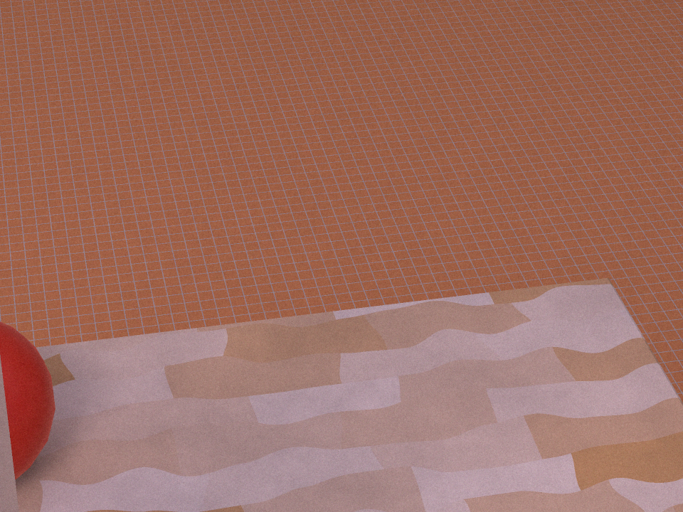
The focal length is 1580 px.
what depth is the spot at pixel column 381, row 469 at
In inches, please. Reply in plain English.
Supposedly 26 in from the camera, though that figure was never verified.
Measured from the camera, the spot at pixel column 381, row 469 is 28.5 in away.

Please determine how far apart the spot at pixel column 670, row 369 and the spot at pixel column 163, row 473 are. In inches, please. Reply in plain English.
Measured in 3D, the distance from the spot at pixel column 670, row 369 to the spot at pixel column 163, row 473 is 52.6 in.

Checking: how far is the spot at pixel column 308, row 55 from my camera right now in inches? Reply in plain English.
The z-distance from the camera to the spot at pixel column 308, row 55 is 102.1 in.

